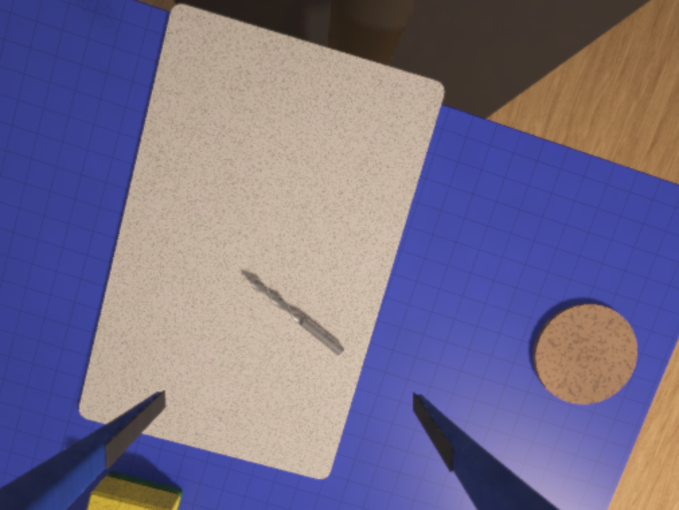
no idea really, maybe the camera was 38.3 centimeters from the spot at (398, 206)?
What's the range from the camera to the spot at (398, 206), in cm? 27.5 centimeters
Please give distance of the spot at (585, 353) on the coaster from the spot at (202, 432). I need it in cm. 33.2 centimeters
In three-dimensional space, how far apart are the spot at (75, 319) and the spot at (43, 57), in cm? 20.9 centimeters
